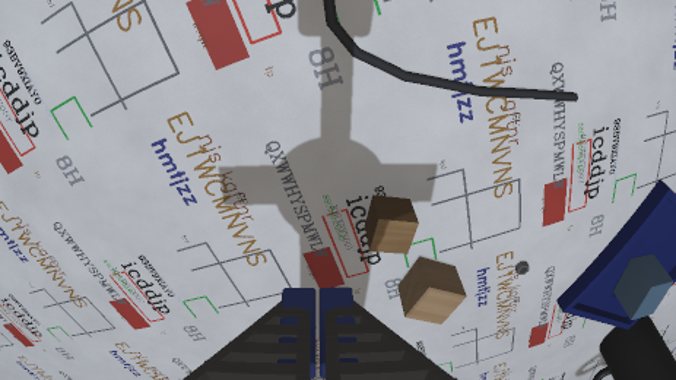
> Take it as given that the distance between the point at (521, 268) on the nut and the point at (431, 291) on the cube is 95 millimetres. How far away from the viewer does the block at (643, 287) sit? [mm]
295
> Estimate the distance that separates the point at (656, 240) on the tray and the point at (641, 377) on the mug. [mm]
164
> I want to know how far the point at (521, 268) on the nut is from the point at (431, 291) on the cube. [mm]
95
